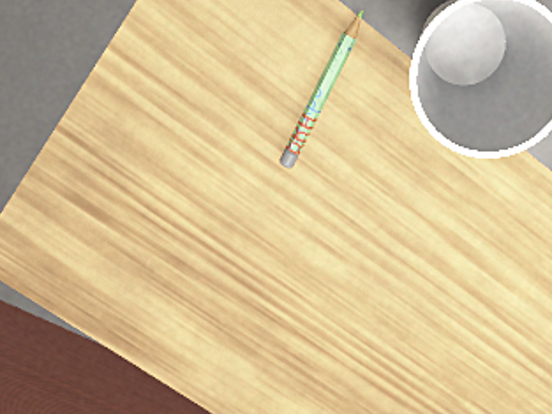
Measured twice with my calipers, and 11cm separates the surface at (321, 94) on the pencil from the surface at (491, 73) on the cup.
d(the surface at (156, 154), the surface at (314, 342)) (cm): 17.8
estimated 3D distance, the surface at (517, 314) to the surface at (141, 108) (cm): 30
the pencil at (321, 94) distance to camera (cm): 52.9
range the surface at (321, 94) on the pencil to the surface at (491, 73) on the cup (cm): 11
